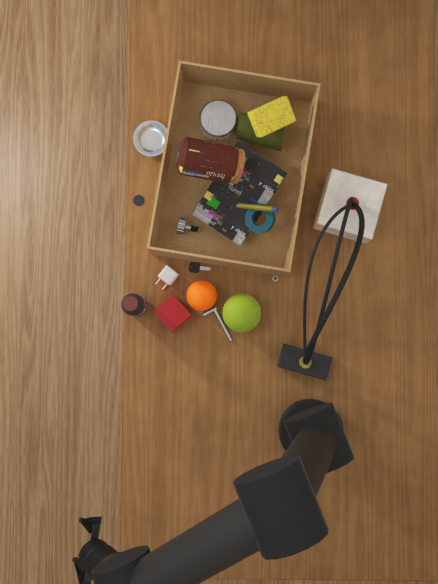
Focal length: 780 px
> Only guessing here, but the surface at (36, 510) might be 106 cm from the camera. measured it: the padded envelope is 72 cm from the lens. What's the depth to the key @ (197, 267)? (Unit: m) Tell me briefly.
1.71 metres, roughly.
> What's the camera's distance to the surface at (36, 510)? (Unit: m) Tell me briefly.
About 2.28 metres from the camera.
